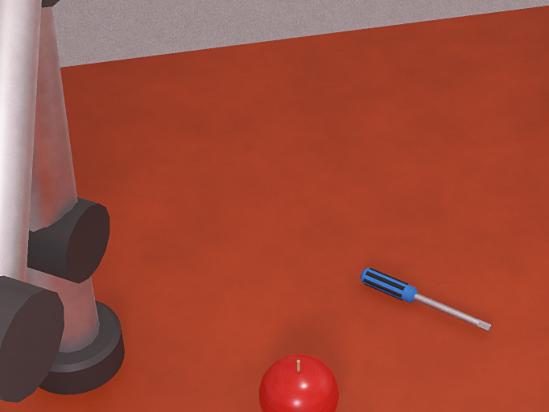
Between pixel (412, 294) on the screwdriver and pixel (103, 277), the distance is 27 cm.
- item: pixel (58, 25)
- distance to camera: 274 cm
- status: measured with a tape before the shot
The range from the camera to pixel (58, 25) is 274 cm.
